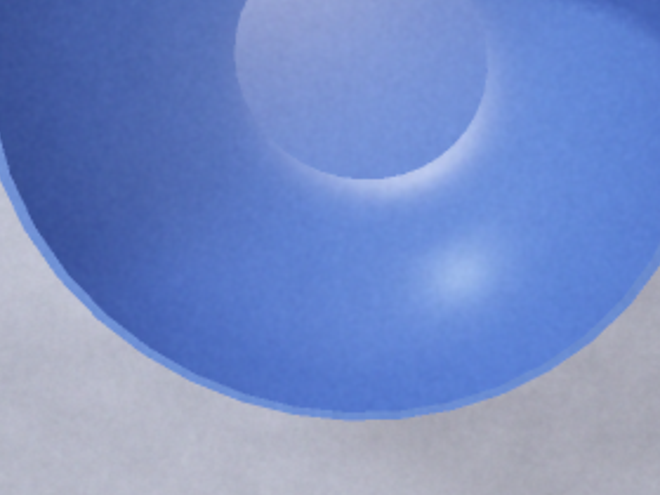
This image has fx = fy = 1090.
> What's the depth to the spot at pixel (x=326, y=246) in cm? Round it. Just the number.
33
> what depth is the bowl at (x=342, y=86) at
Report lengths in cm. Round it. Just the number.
31
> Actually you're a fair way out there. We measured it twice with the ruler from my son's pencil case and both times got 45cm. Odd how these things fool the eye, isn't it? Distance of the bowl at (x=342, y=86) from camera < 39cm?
no
